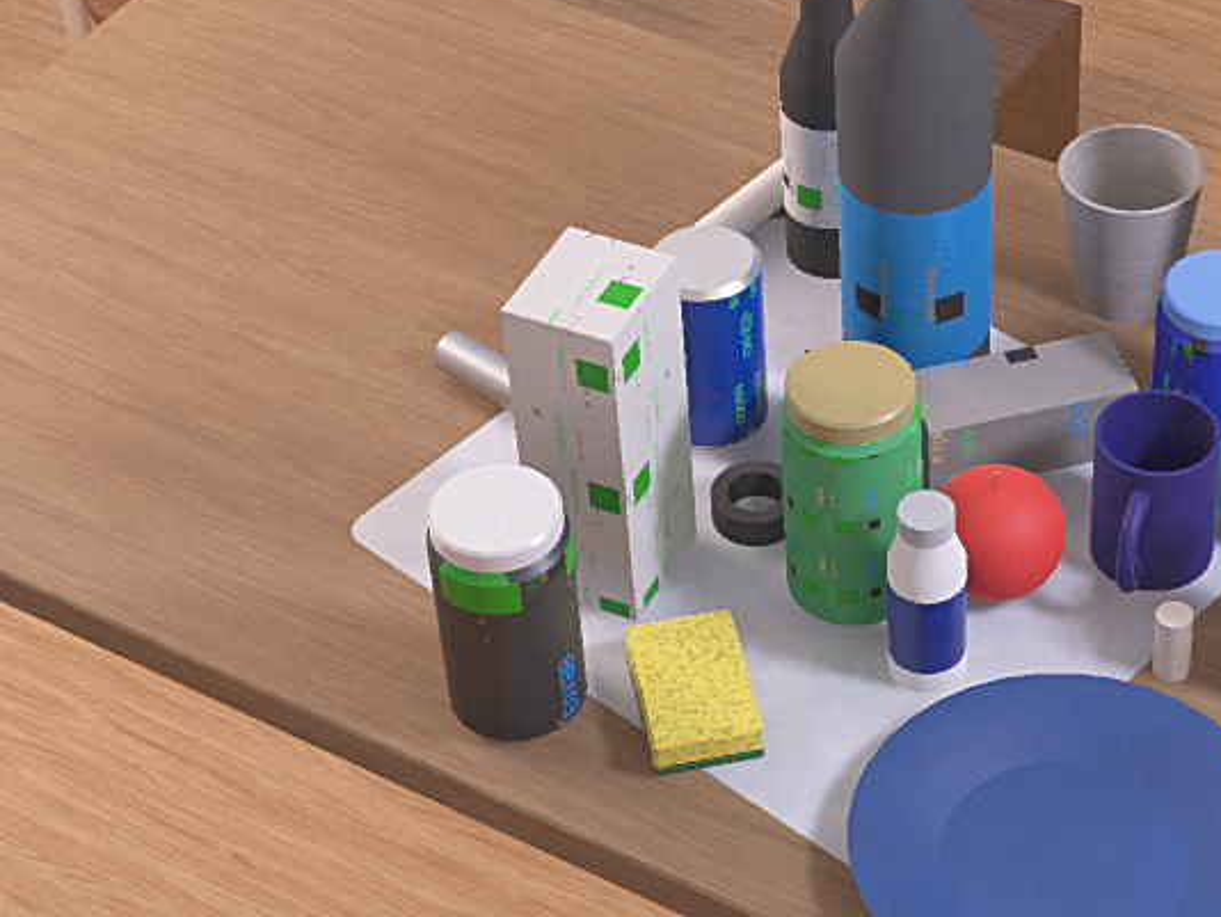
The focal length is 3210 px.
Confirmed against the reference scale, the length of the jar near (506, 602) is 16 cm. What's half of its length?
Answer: 8 cm
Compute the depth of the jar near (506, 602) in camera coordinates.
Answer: about 171 cm
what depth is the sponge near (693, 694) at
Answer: about 178 cm
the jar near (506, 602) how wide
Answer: about 8 cm
